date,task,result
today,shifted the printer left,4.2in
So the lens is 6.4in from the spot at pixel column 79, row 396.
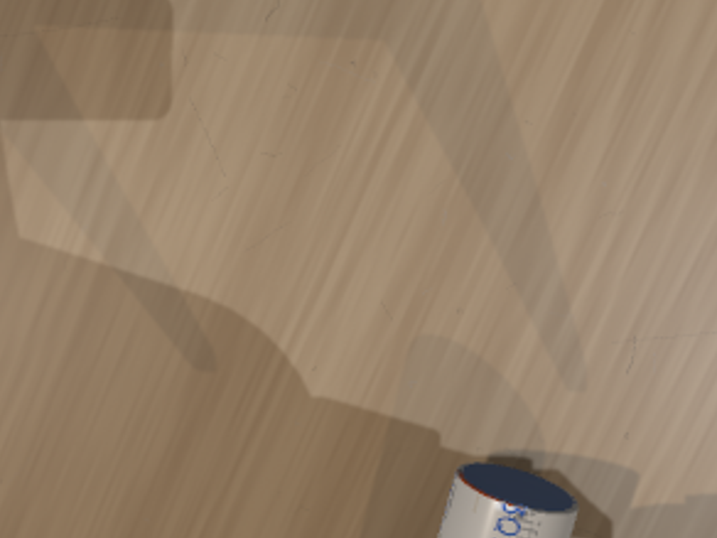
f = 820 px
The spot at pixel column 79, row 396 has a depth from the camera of 6.4in.
